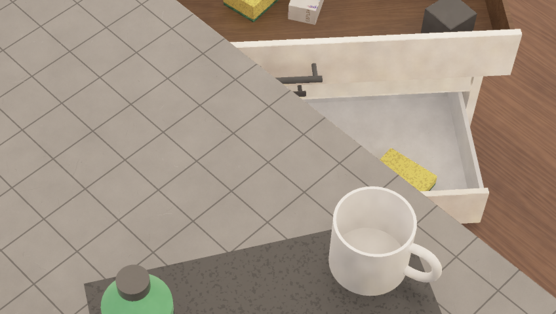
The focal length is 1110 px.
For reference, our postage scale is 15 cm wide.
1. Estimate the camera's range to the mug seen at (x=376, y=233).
Close to 117.7 cm.
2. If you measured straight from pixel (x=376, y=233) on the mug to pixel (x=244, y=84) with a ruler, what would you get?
That's roughly 25.4 cm.
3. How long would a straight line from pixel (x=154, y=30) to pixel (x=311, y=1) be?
Estimated: 54.6 cm.
